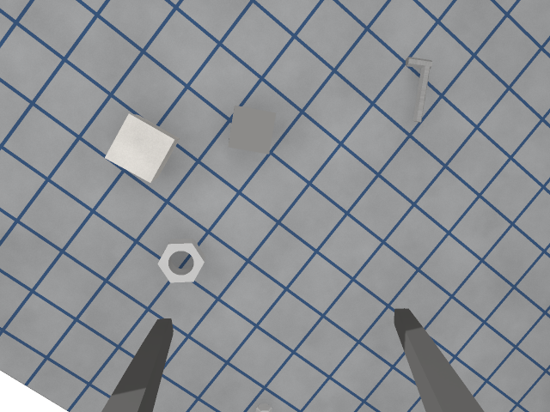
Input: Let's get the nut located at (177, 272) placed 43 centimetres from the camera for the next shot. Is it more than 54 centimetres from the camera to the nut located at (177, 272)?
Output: no
